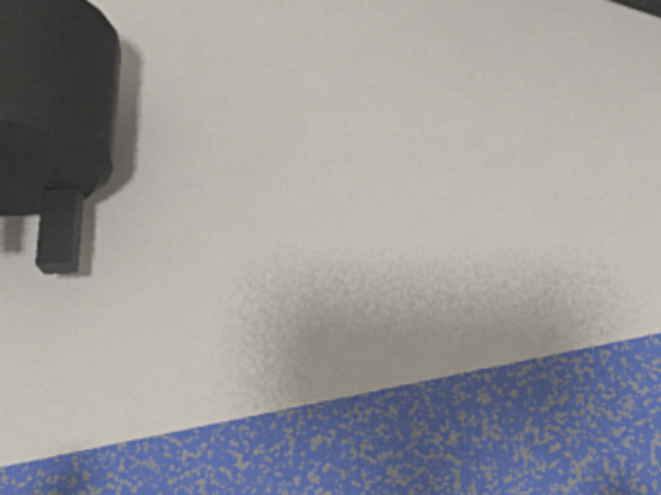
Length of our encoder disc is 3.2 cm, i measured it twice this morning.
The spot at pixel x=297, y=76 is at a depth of 23.8 cm.
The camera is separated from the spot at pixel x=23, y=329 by 22.3 cm.
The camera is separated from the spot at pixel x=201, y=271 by 22.4 cm.
